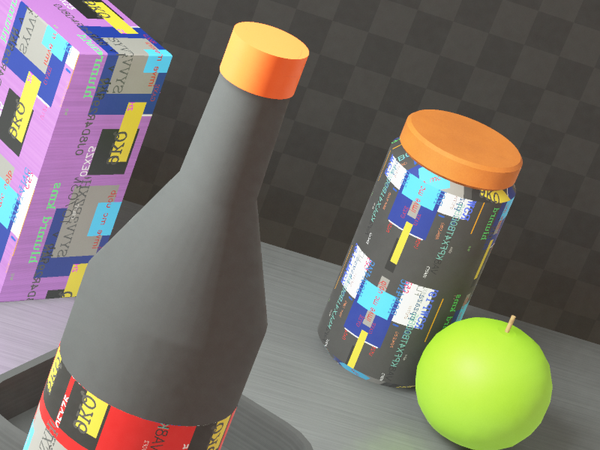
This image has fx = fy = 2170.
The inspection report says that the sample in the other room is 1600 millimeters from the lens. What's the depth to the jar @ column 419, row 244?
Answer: 1218 millimeters
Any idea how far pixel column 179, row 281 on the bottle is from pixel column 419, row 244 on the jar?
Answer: 407 millimeters
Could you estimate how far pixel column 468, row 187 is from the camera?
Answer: 1207 millimeters
